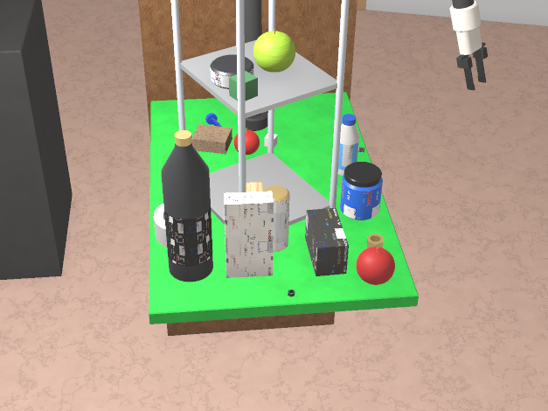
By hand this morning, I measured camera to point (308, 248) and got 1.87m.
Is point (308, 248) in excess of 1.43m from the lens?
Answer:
yes
